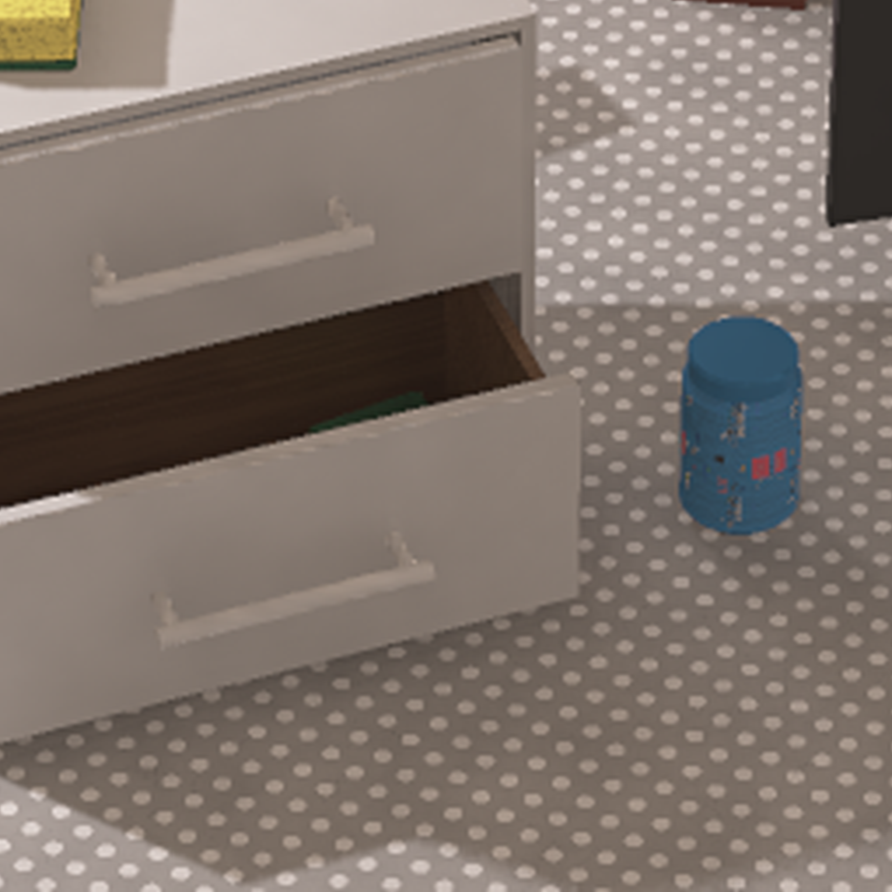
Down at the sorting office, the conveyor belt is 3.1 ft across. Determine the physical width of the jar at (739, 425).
0.2 ft wide.
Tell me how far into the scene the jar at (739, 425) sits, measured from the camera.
Estimated at 10.2 ft.
